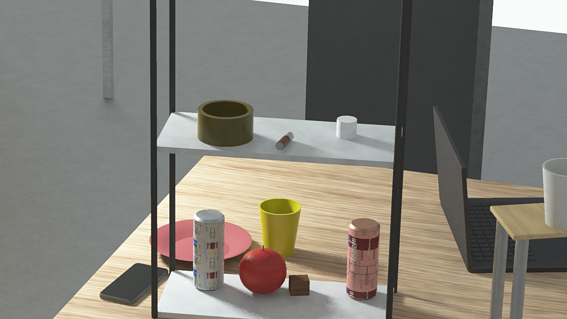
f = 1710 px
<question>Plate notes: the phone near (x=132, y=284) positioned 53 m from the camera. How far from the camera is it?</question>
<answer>53 m can't be right. It looks like about 2.96 m.</answer>
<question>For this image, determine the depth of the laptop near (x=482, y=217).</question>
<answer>3.25 m</answer>
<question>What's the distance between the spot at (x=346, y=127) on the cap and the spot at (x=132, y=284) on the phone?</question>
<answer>0.48 m</answer>
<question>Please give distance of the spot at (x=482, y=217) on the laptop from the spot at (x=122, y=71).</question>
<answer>3.51 m</answer>
